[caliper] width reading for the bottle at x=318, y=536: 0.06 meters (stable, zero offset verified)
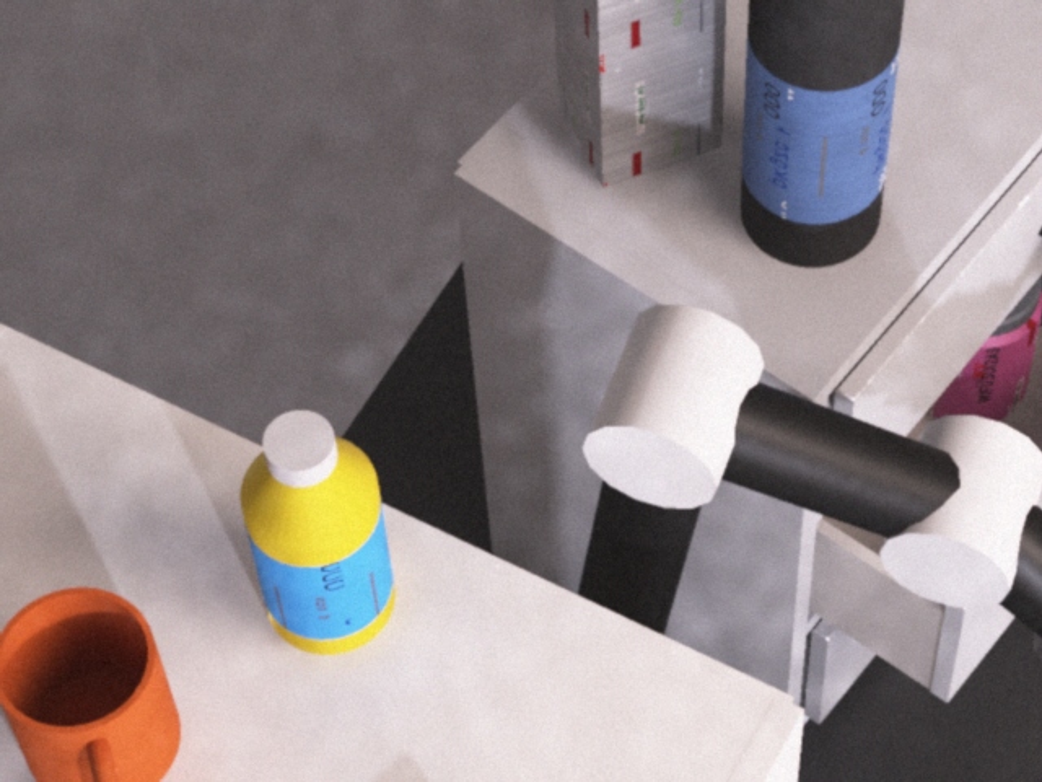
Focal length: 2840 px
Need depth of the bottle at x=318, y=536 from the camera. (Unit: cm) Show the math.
Physical span = 6.0 cm (as stated)
Edge pixels: (251, 544), (382, 520)
Apparent span = sqrt((382 - 251)**2 + (544 - 520)**2) = 133 px
Distance from the camera = focal length * physical span / apparent span = 2840 * 6.0 / 133 = 128.1 cm
